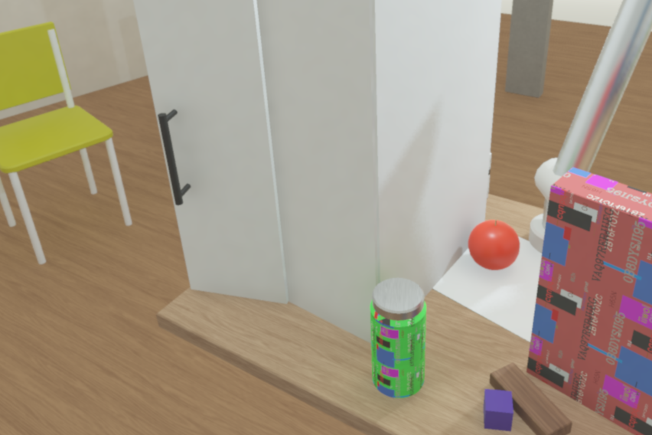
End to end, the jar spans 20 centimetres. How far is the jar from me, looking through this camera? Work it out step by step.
Actual size = 20.0 cm (given)
Edges: (398, 278), (398, 397)
Apparent size = 397 - 278 = 119 px
Focal length ≈ 630 px
Depth = focal length · actual size / apparent size = 630 · 20.0 / 119 = 105.9 cm
